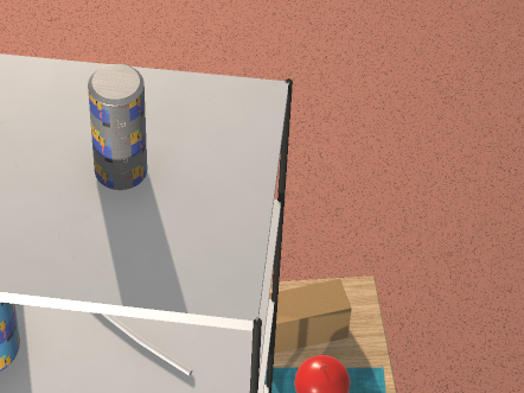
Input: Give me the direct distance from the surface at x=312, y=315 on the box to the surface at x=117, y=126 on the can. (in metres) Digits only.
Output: 0.72
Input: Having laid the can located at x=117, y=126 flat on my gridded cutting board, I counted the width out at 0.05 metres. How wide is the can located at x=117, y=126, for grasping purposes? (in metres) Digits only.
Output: 0.05
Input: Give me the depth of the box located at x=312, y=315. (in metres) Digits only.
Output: 2.09
